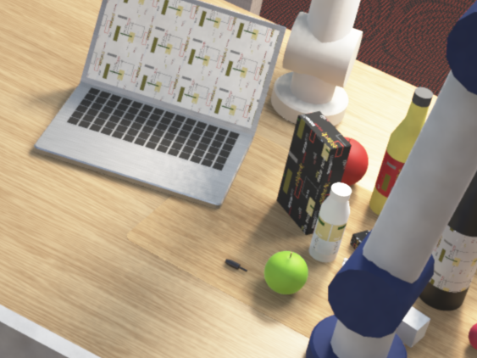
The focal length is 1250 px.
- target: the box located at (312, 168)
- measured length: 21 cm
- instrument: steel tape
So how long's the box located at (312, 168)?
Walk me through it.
Actual span ≈ 21.0 cm (as stated)
Answer: 21.0 cm
